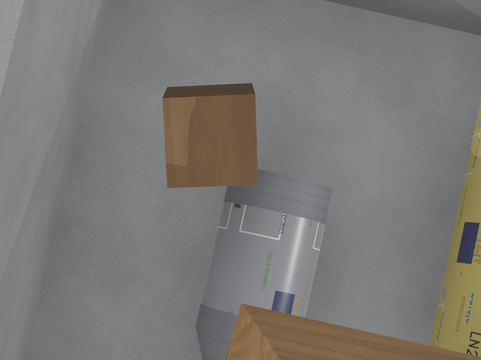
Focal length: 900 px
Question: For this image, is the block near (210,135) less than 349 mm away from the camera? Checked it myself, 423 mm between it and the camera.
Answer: no

